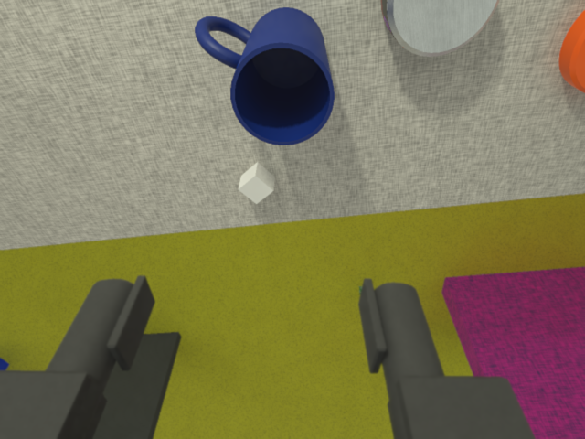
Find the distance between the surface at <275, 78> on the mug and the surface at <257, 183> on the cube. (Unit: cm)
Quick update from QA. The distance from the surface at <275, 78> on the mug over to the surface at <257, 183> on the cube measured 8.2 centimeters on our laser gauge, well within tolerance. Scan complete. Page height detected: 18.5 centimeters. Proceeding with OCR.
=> 8.2 centimeters
